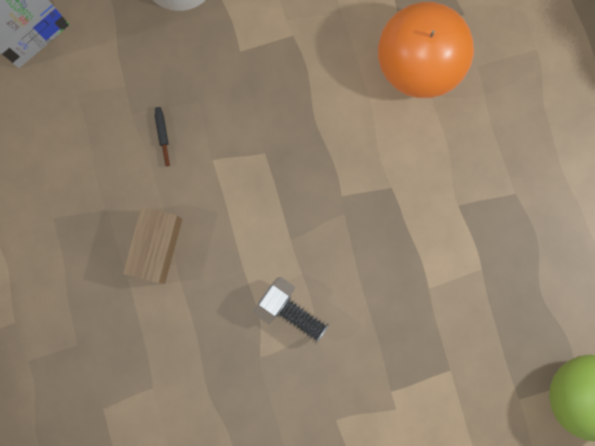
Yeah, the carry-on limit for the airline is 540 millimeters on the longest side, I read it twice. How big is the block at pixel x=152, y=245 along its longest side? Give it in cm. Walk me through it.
Distance from the camera ≈ 62.9 cm
Opposite edges: (144, 278), (162, 212)
Span in pixels = √((162 - 144)² + (278 - 212)²) = 68 px
Focal length ≈ 810 px
Real span = distance from the camera · span in pixels / focal length = 62.9 · 68 / 810 = 5.3 cm
